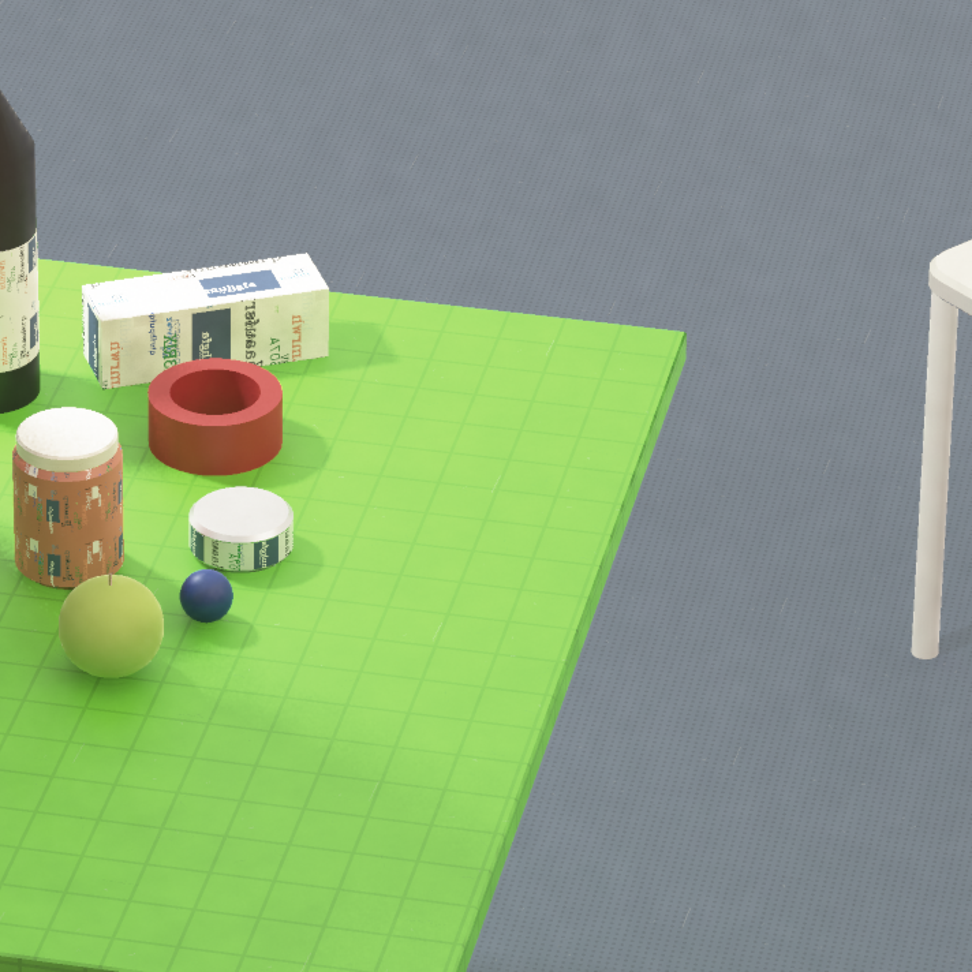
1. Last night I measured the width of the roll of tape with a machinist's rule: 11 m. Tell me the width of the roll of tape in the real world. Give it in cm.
Roughly 11 centimeters. The 11 m figure must have the wrong number or unit.
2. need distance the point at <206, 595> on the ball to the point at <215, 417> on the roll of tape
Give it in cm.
~26 centimeters
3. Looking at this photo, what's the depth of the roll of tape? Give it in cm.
~532 centimeters
